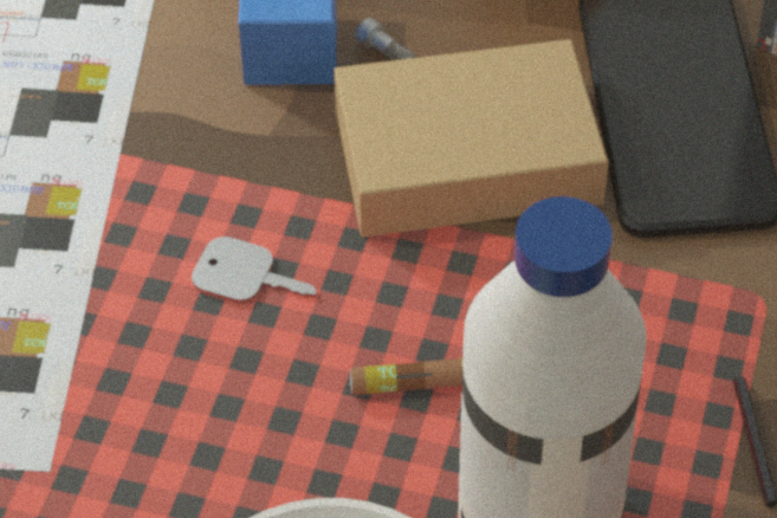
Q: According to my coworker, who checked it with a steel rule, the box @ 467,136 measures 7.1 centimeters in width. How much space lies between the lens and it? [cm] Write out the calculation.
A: Physical span = 7.1 cm (your figure)
Opposite edges: (460, 53), (483, 220)
Span in the image = √((483 - 460)² + (220 - 53)²) = 169 px
Focal length ≈ 2160 px
Depth = focal length · physical span / span in the image = 2160 · 7.1 / 169 = 90.7 cm
